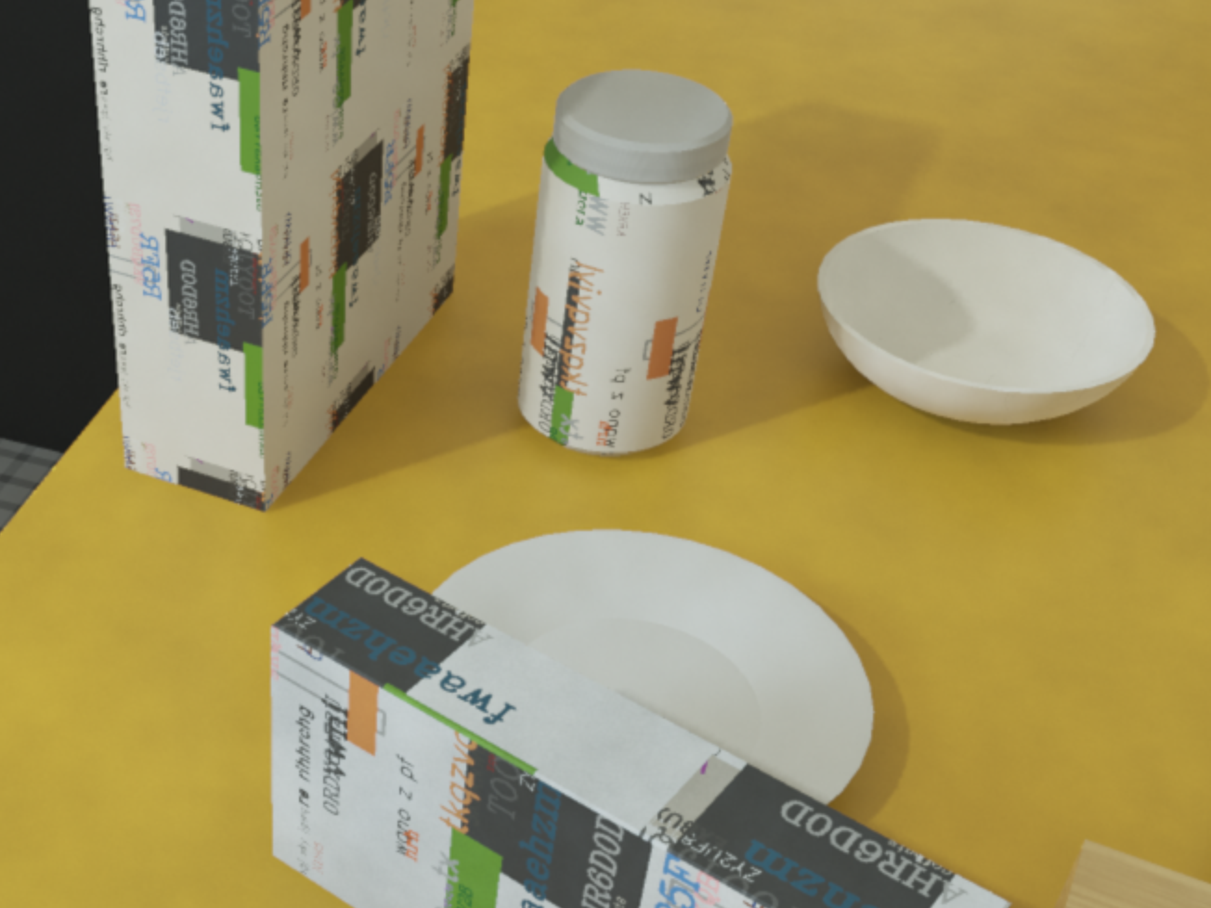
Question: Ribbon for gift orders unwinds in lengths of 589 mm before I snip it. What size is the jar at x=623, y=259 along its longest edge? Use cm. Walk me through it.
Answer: Distance from the camera ≈ 64.6 cm
Endpoints: (606, 453), (646, 71)
Span in the image = √((646 − 606)² + (453 − 71)²) = 384 px
Focal length ≈ 1770 px
True span = distance from the camera × span in the image ÷ focal length = 64.6 × 384 ÷ 1770 = 14.0 cm
